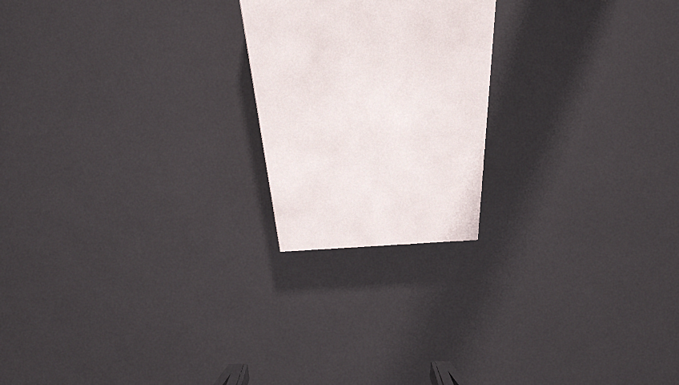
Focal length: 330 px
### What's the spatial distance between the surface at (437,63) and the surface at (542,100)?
9.7 centimetres

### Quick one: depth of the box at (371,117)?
21.3 centimetres

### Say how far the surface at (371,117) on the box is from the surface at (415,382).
28.1 centimetres

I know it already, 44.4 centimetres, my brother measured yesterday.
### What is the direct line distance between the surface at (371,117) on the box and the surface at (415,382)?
44.4 centimetres

